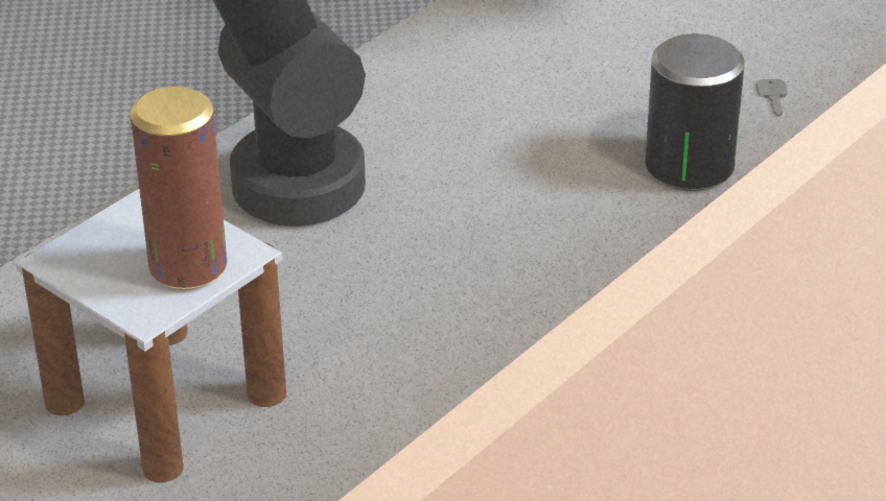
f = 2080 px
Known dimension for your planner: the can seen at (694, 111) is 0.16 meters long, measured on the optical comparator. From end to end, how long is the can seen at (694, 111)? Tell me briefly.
It's 0.16 meters long.
